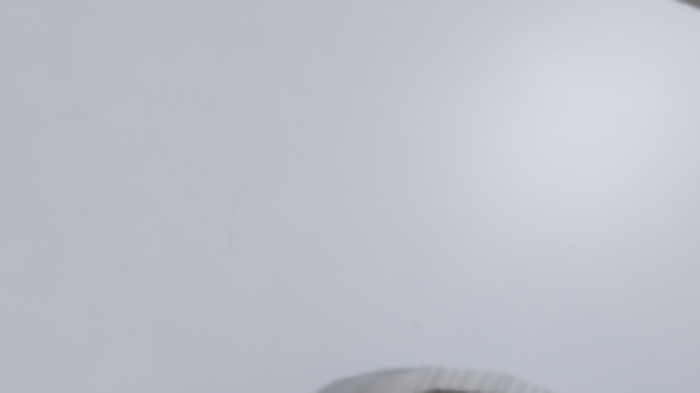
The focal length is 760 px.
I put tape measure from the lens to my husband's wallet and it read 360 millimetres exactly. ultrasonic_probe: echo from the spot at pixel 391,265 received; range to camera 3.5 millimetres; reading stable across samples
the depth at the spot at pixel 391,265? It looks closer to 165 millimetres, so I'd double-check that 3.5 millimetres.
